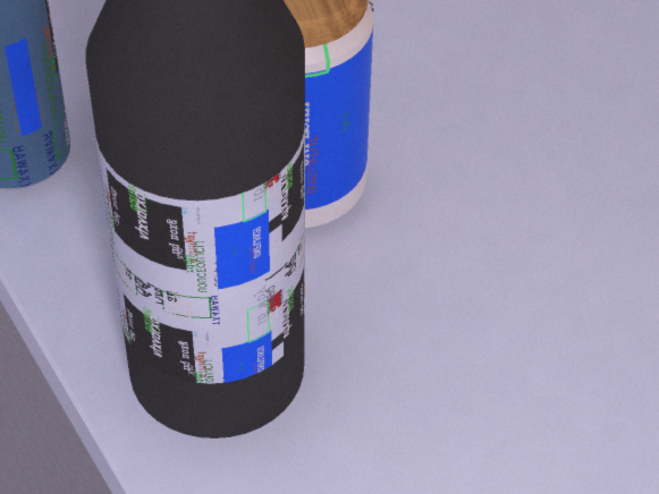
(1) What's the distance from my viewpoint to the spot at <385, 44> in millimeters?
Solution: 836 millimeters.
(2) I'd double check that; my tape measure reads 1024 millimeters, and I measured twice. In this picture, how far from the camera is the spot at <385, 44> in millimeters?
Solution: 1024 millimeters.
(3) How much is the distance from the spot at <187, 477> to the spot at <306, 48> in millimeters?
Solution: 225 millimeters.
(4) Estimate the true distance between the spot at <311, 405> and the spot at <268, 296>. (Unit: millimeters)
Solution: 107 millimeters.
